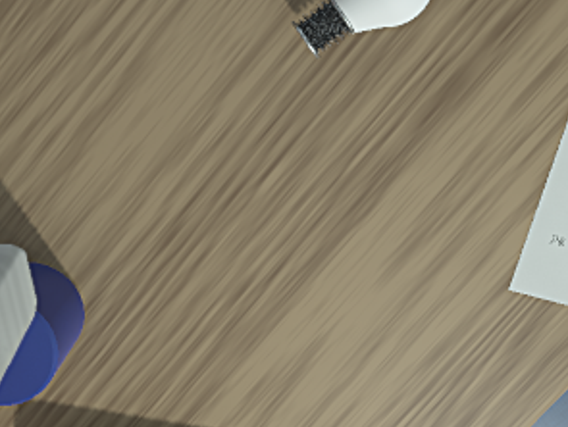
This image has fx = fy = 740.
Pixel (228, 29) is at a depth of 11.1 inches.
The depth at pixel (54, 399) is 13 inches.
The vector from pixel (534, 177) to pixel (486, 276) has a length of 1.8 inches.
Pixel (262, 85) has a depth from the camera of 11.5 inches.
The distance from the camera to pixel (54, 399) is 13 inches.
